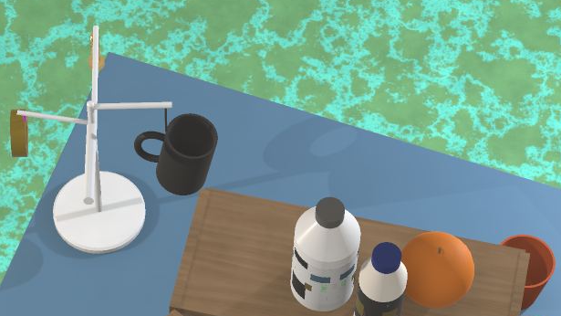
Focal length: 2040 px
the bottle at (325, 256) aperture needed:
0.07 m
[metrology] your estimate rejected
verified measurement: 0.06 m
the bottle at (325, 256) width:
0.06 m
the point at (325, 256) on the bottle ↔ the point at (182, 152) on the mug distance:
0.6 m
